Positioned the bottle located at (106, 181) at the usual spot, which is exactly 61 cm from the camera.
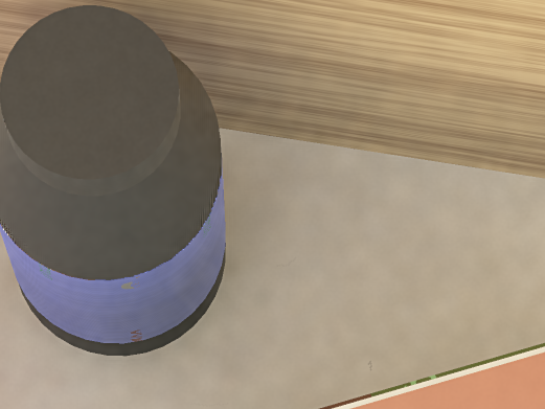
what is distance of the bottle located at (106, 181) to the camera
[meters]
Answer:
0.61 m
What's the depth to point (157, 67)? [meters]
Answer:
about 0.611 m
